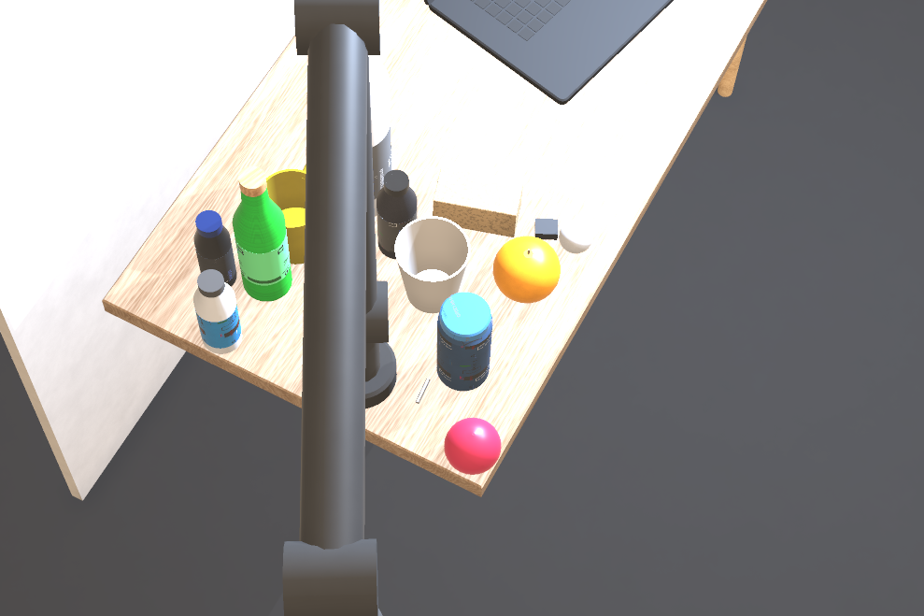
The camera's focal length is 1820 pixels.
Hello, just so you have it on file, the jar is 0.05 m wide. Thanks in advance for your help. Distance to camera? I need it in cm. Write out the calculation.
Physical span = 5.0 cm (from the question)
Endpoints: (438, 340), (491, 342)
Span in the image = sqrt((491 - 438)^2 + (342 - 340)^2) = 53 px
Depth = focal length * physical span / span in the image = 1820 * 5.0 / 53 = 171.7 cm
